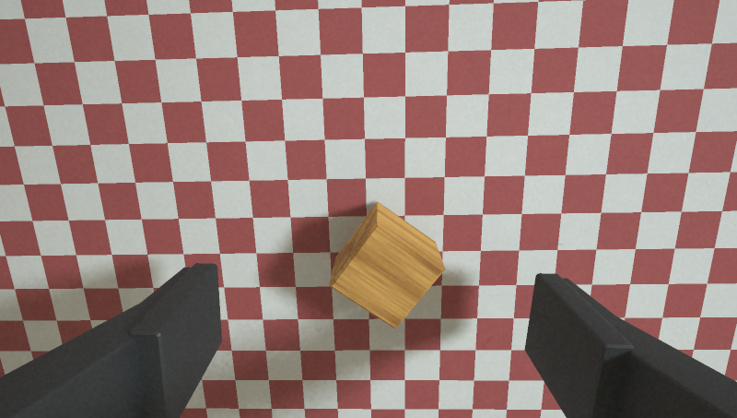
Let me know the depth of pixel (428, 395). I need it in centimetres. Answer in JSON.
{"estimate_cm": 16.3}

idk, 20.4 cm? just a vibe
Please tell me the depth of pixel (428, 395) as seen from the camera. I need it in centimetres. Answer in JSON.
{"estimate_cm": 16.3}

